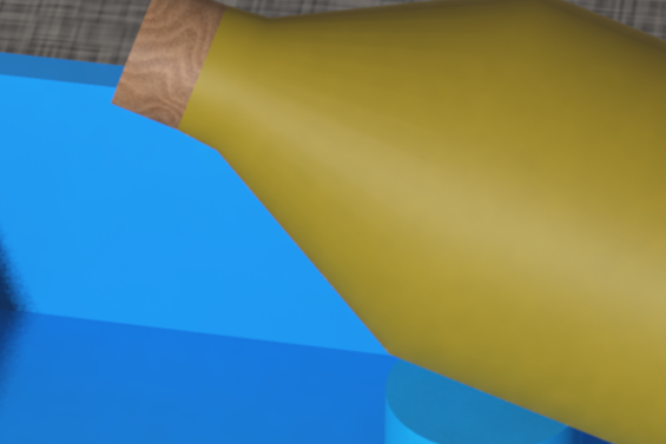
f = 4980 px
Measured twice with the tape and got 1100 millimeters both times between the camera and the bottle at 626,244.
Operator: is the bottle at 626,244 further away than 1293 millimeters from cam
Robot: no
